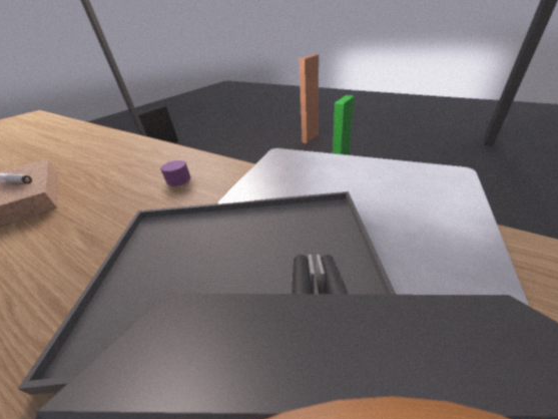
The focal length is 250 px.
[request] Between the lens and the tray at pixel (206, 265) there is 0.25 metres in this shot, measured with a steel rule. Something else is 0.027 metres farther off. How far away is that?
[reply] That comes to 0.277 metres.
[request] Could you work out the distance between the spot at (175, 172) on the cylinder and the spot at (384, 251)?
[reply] I get 0.298 metres.
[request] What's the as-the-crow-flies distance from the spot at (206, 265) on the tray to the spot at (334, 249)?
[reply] I get 0.126 metres.
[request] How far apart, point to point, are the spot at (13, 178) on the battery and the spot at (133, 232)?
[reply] 0.213 metres
